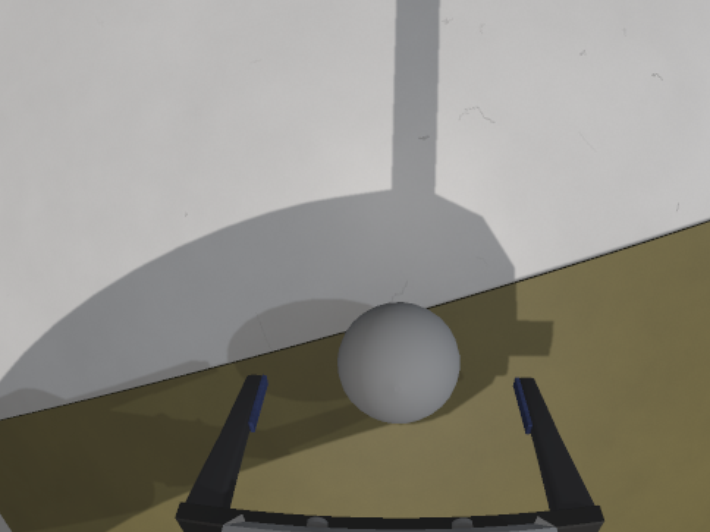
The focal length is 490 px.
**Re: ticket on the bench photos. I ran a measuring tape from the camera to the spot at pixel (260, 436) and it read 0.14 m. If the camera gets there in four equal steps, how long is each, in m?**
0.035 m

